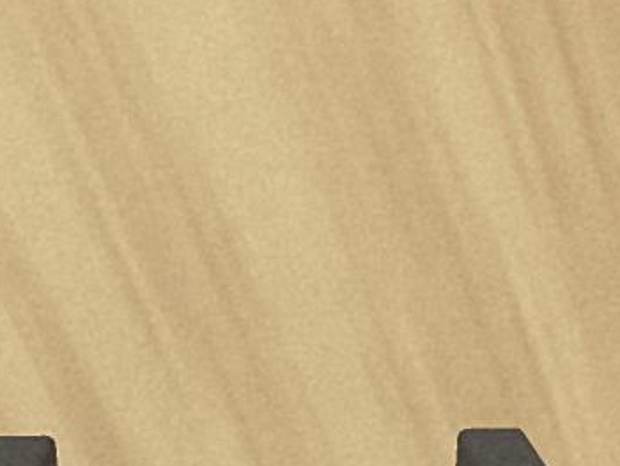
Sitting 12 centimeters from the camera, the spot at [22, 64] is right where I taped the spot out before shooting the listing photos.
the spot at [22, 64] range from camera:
12 centimeters
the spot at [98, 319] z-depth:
13 centimeters
